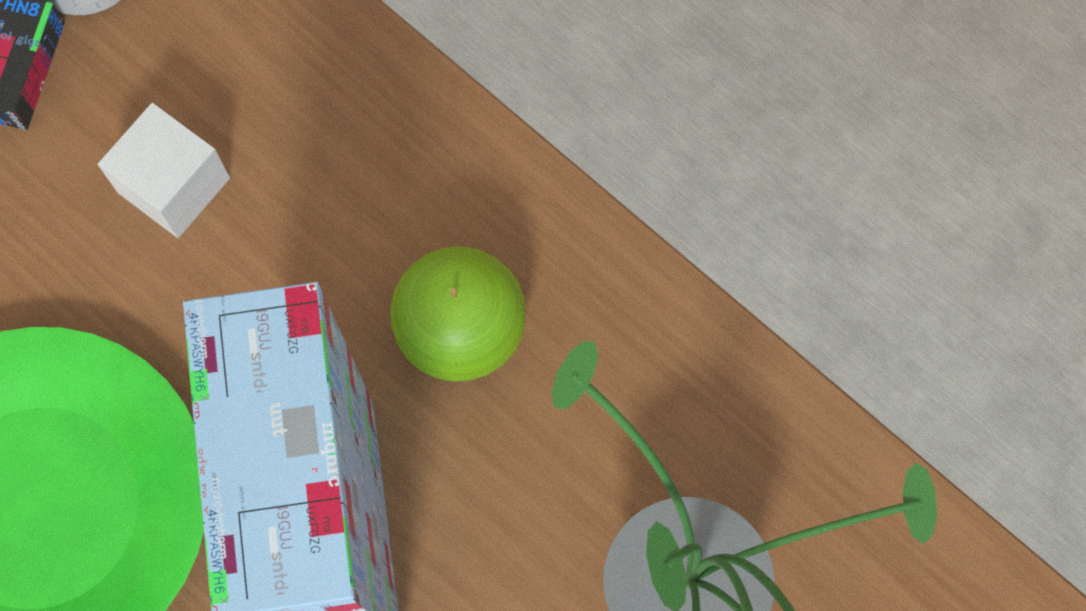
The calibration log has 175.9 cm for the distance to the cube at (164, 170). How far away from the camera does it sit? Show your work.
Depth = 175.9 cm, as given
There's nothing to calculate: the depth is 175.9 cm.
